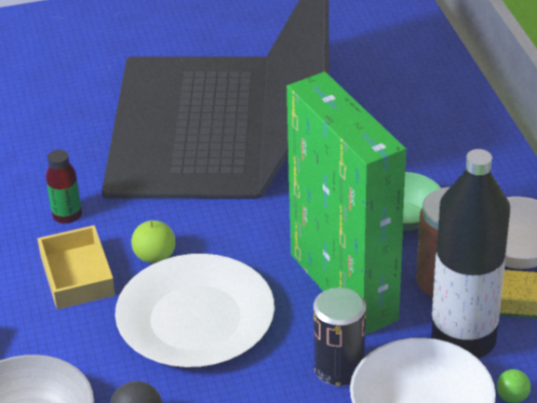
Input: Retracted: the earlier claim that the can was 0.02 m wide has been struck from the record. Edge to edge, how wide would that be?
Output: About 0.06 m.
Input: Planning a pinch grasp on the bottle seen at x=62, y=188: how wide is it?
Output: About 0.04 m.
